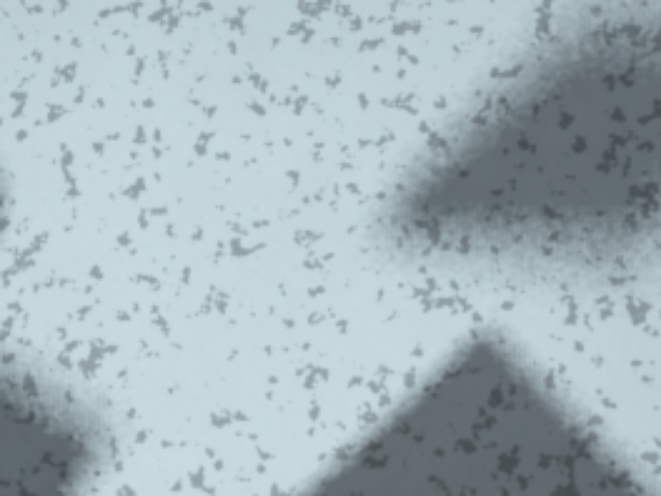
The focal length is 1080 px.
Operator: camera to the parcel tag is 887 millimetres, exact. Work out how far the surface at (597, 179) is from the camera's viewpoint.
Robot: 205 millimetres
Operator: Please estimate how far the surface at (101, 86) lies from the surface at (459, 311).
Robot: 90 millimetres
